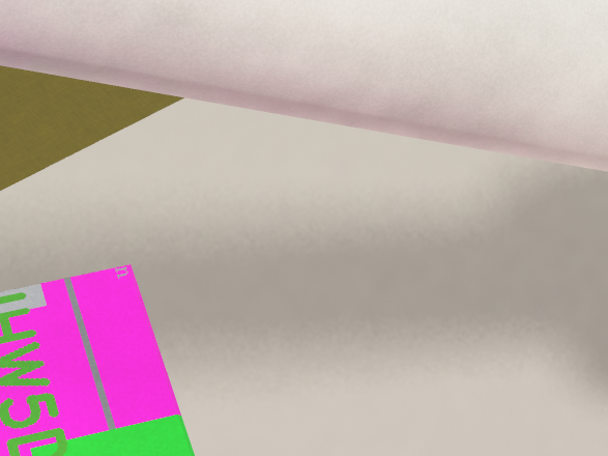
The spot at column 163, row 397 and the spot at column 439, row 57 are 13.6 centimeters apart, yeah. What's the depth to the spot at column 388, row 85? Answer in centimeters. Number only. 45.6
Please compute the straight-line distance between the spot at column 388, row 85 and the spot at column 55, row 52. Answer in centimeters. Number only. 9
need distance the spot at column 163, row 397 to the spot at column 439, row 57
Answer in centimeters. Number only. 13.6
